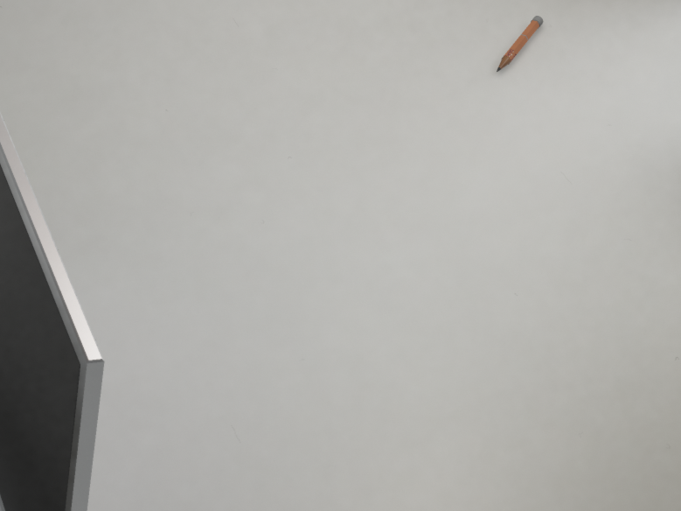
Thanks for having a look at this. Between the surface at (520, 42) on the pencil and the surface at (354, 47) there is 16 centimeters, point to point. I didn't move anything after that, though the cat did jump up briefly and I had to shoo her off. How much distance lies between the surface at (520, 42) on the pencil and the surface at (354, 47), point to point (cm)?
16 cm

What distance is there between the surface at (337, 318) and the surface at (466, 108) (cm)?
30.9 cm

